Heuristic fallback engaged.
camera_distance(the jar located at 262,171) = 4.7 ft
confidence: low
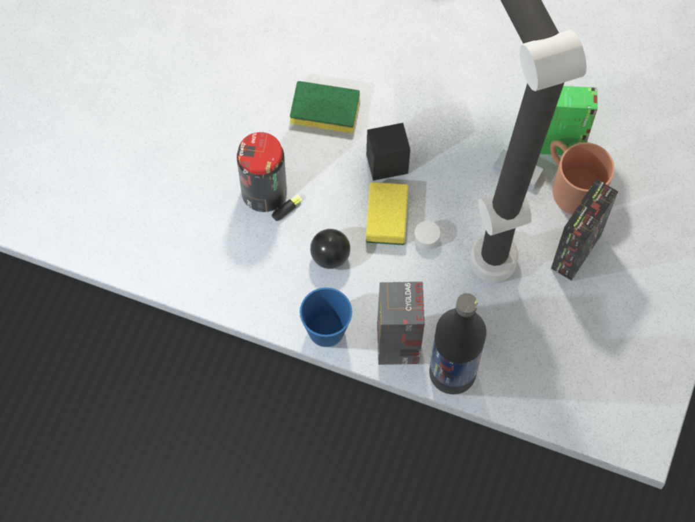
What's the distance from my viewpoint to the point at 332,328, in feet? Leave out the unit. 8.1
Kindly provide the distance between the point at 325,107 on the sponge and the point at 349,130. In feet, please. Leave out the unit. 0.2
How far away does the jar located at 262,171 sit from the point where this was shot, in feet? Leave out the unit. 7.9
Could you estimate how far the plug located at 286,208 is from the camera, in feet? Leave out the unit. 8.3
